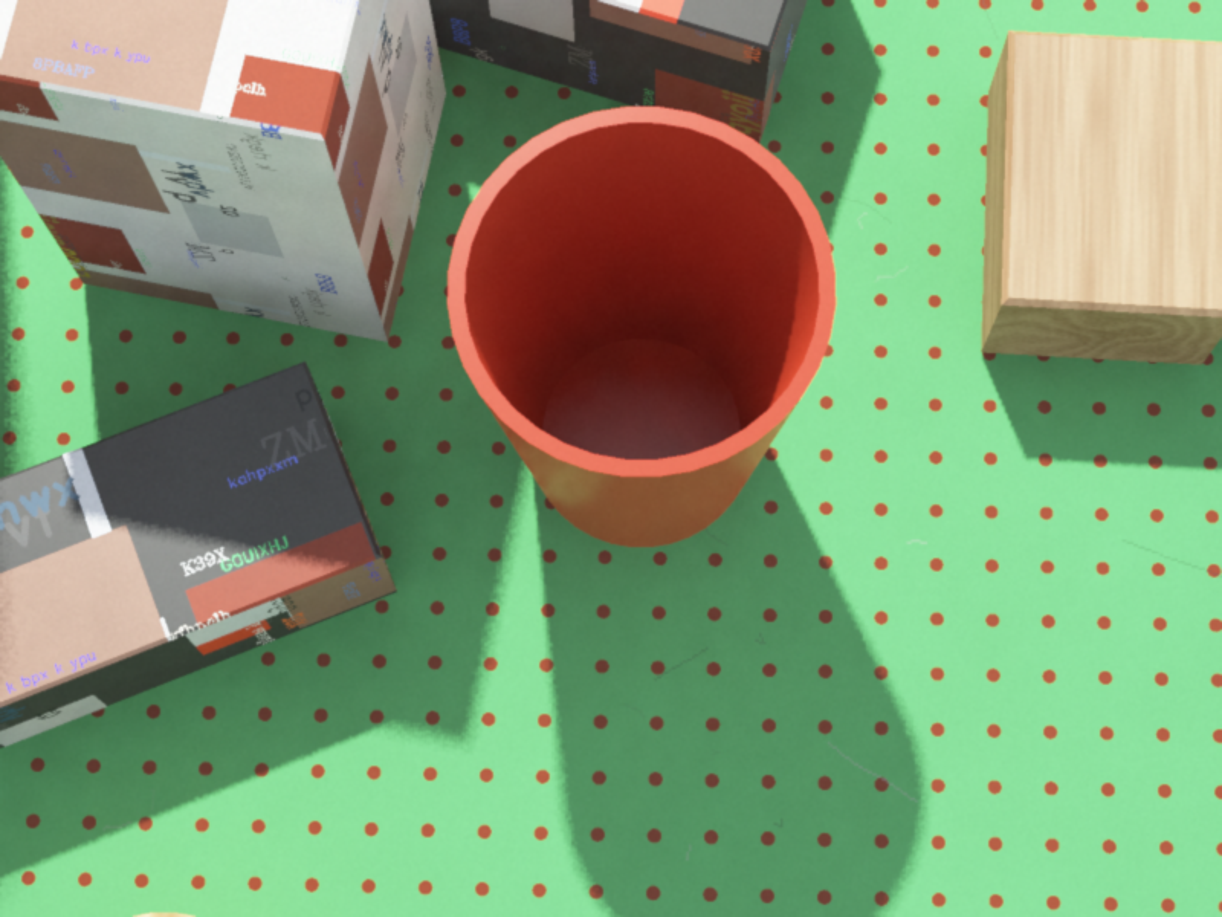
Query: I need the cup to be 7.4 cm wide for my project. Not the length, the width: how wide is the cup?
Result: 6.9 cm
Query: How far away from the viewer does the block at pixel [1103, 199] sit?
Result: 54 cm
